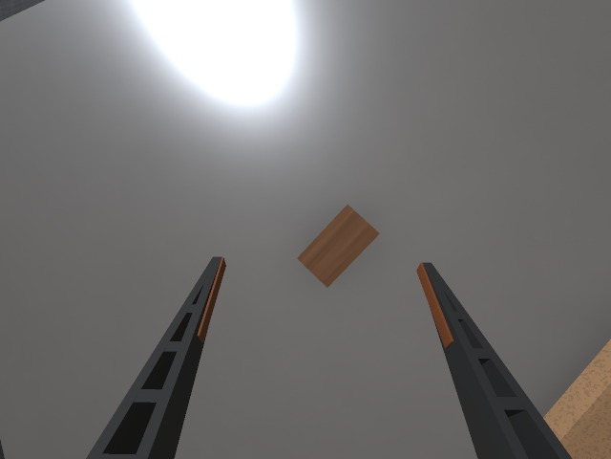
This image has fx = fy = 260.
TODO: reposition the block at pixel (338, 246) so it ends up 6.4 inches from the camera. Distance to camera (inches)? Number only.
6.5
